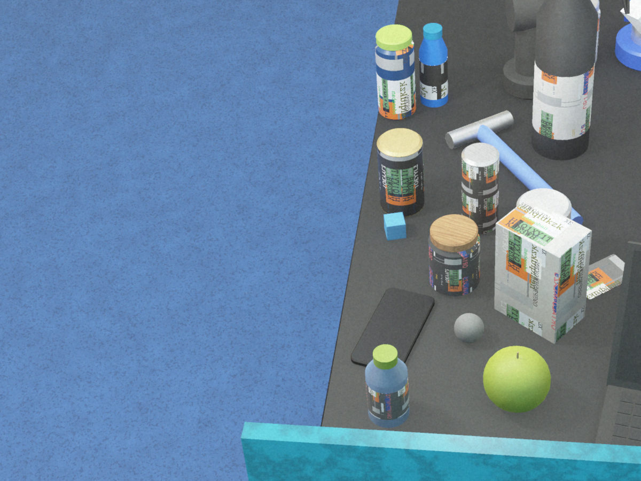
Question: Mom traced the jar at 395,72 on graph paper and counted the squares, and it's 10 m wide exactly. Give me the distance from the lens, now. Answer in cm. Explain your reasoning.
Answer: 10 m can't be right, so I'll go by the picture.
Actual size: about 6.0 cm
Opposite edges: (376, 73), (414, 71)
Size in the image = sqrt((414 - 376)^2 + (73 - 71)^2) = 38 px
Focal length: about 1300 px
Distance = focal length * actual size / size in the image = 1300 * 6.0 / 38 = 205.3 cm
